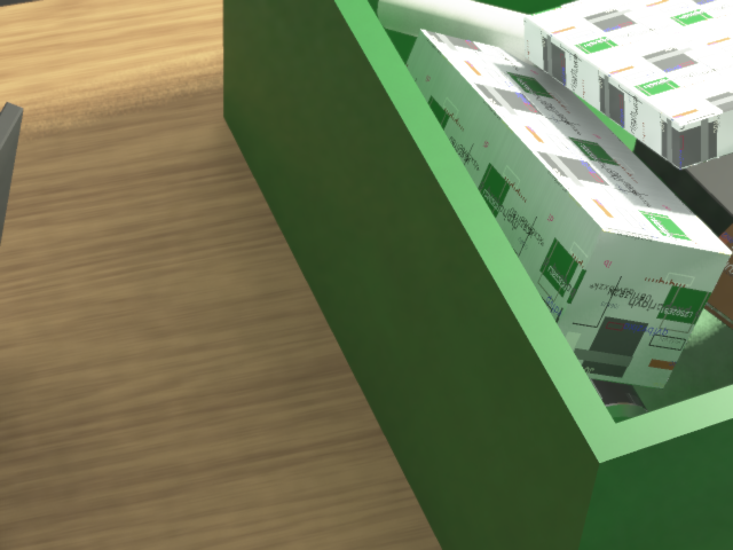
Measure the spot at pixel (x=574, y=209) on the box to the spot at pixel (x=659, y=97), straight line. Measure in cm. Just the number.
7.2
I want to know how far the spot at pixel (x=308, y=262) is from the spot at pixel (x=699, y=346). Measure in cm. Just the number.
20.6
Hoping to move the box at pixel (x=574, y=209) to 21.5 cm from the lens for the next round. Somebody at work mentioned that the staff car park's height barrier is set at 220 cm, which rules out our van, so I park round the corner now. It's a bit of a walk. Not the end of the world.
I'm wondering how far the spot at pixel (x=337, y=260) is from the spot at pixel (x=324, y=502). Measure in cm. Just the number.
11.9
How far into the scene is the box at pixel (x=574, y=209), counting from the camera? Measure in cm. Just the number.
88
